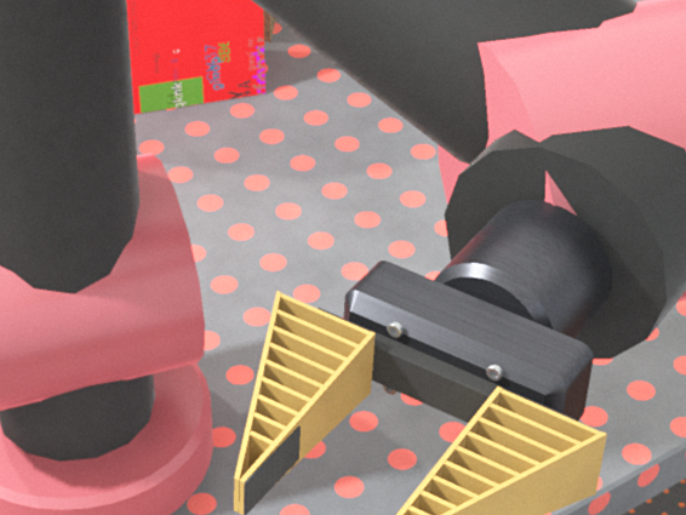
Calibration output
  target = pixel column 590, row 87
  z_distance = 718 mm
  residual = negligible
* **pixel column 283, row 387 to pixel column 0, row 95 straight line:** 336 mm
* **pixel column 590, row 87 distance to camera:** 718 mm
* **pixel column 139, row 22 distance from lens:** 1372 mm
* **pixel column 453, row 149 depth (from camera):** 777 mm
